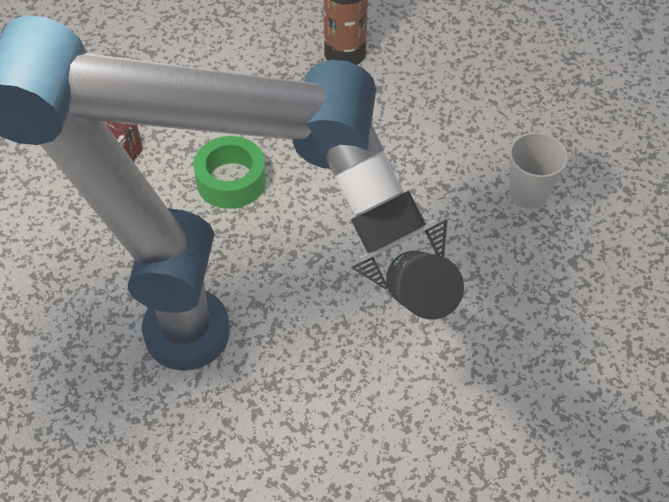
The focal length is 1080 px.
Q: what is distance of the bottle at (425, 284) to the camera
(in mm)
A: 1267 mm
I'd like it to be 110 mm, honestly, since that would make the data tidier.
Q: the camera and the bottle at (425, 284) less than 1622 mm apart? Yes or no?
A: yes
